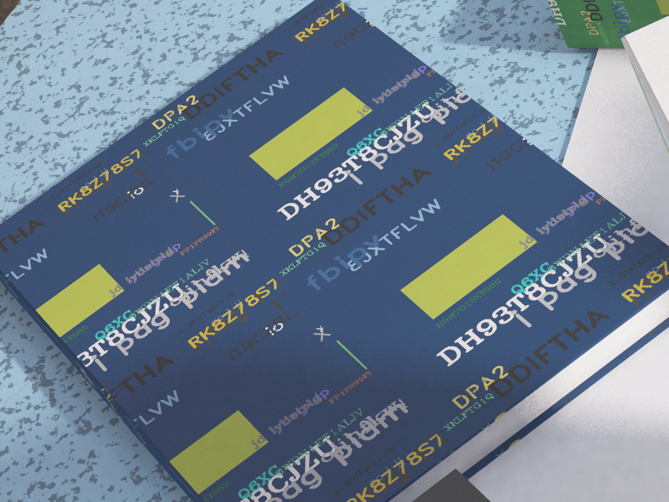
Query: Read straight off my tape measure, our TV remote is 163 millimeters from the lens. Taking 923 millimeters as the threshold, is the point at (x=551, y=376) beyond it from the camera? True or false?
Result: false
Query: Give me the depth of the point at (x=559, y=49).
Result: Depth: 819 millimeters.
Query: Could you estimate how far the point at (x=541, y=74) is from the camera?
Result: Approximately 814 millimeters.
